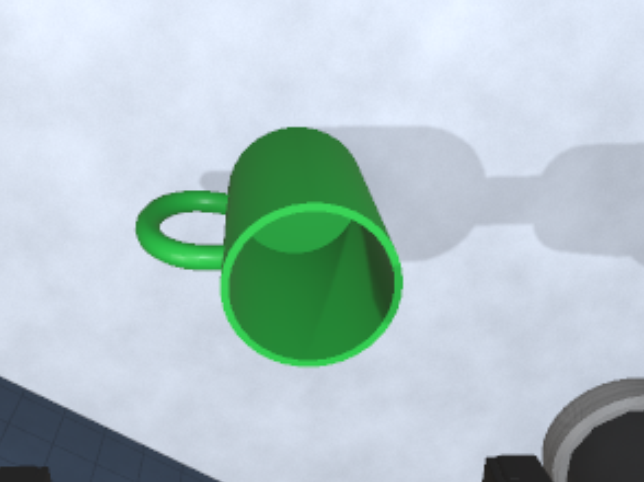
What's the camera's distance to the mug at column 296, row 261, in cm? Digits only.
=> 36.6
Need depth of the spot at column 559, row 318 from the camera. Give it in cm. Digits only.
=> 40.8
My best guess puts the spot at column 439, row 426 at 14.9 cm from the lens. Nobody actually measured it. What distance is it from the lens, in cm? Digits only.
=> 42.9
